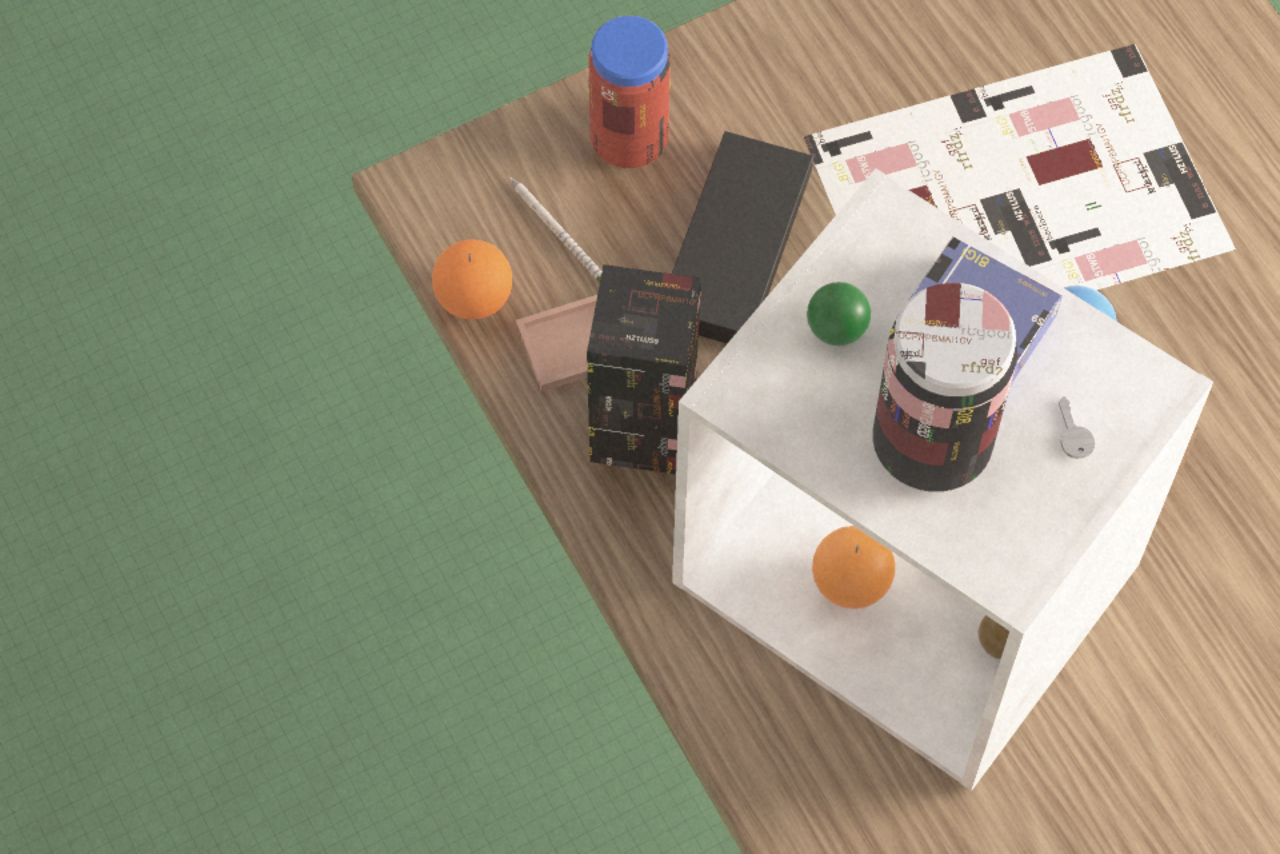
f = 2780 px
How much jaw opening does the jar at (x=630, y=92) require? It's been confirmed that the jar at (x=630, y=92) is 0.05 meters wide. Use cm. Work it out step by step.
Actual size = 5.0 cm (your figure)
There's nothing to calculate: the width is 5.0 cm.
